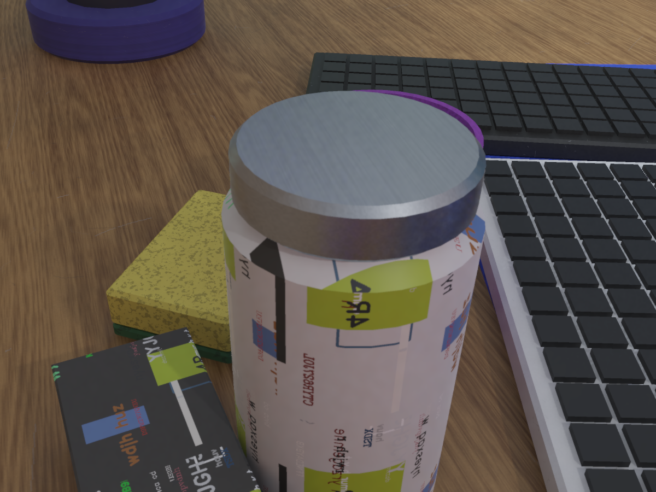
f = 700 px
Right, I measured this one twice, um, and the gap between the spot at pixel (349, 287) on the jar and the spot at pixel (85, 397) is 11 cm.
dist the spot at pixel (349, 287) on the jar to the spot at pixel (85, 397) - 11 cm
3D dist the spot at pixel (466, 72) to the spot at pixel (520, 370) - 27.9 cm
